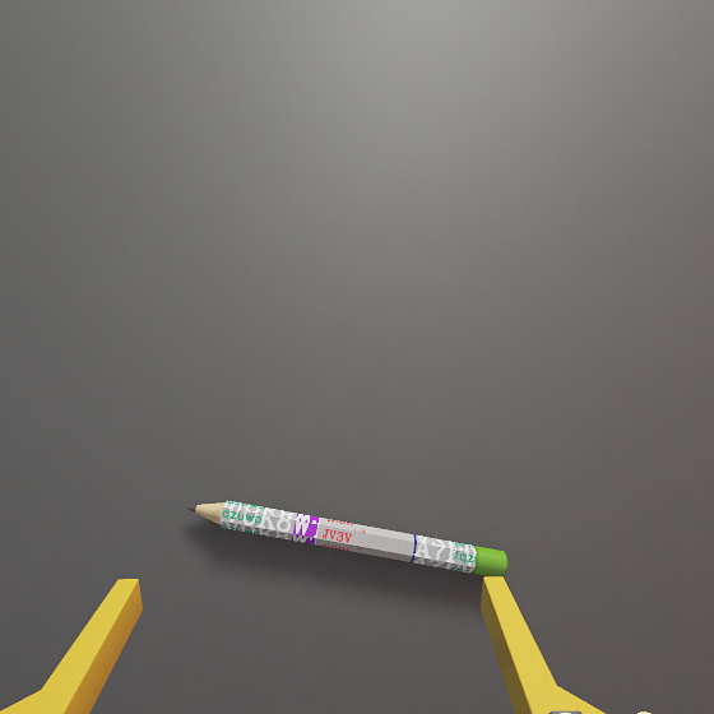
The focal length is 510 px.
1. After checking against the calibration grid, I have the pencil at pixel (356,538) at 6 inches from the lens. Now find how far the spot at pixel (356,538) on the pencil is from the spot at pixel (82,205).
6.1 inches
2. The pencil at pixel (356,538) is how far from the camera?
6 inches
